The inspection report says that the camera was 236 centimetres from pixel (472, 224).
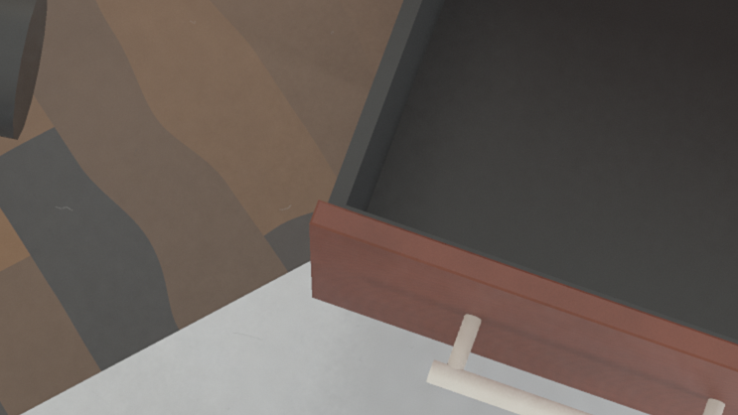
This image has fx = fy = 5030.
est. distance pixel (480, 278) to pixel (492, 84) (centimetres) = 18
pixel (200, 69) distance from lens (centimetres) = 270
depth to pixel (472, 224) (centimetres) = 236
